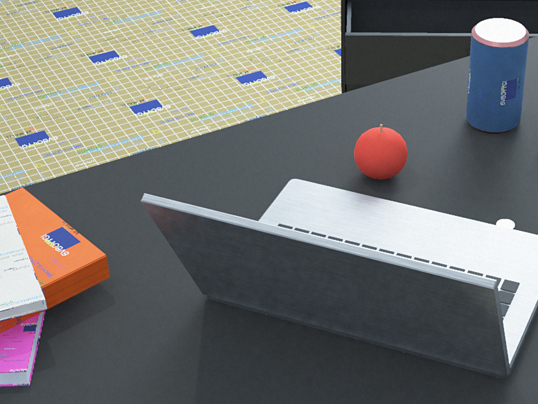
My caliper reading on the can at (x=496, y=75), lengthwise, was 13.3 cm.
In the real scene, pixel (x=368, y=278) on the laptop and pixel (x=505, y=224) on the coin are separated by 33.1 cm, point to point.
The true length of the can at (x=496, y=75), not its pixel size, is 13.3 cm.
